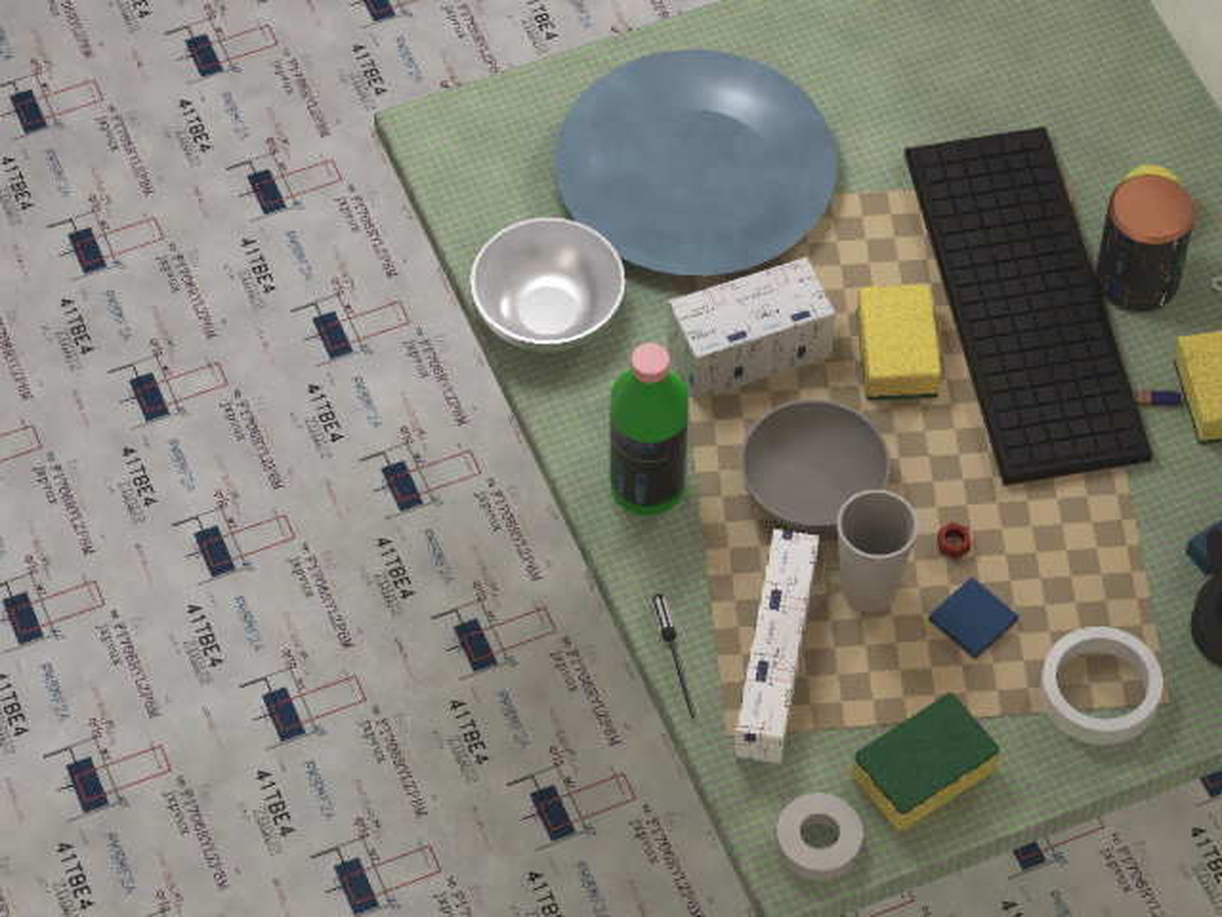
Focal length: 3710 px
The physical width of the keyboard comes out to 0.13 m.
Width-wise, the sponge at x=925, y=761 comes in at 0.07 m.
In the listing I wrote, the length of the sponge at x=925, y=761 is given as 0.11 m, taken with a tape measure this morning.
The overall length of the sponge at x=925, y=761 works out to 0.11 m.
